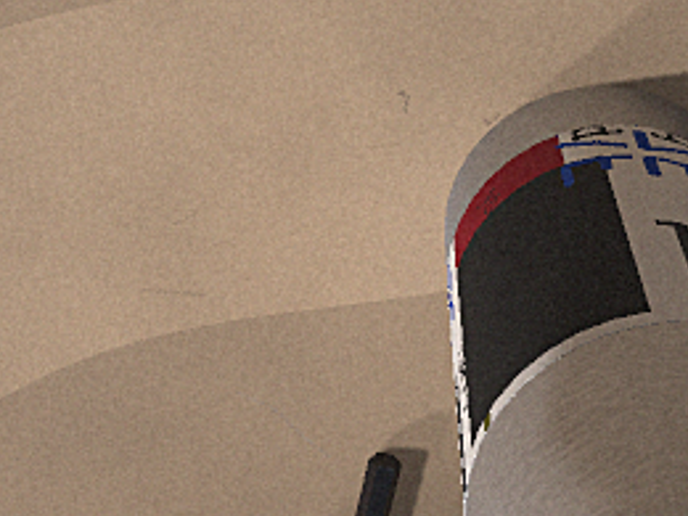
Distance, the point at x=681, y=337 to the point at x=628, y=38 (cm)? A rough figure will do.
From the point at x=681, y=337 to the point at x=628, y=38 it is 7 centimeters.
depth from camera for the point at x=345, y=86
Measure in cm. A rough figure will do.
Measured from the camera, the point at x=345, y=86 is 23 centimeters away.
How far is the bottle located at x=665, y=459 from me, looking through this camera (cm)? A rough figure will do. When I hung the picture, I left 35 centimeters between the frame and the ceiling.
The depth at the bottle located at x=665, y=459 is 15 centimeters.
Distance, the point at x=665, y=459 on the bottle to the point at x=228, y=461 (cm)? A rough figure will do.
A straight line from the point at x=665, y=459 on the bottle to the point at x=228, y=461 would be 11 centimeters long.
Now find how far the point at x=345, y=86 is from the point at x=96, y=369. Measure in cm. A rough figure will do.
A straight line from the point at x=96, y=369 to the point at x=345, y=86 would be 6 centimeters long.
